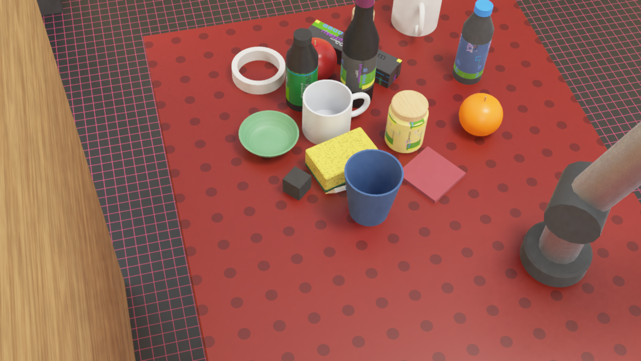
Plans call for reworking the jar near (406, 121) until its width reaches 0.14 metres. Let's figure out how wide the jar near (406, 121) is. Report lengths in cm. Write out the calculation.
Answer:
Depth: about 131.8 cm
Opposite edges: (387, 117), (426, 125)
Size in pixels = sqrt((426 - 387)^2 + (125 - 117)^2) = 40 px
Focal length: about 810 px
Physical size = depth * size in pixels / focal length = 131.8 * 40 / 810 = 6.5 cm
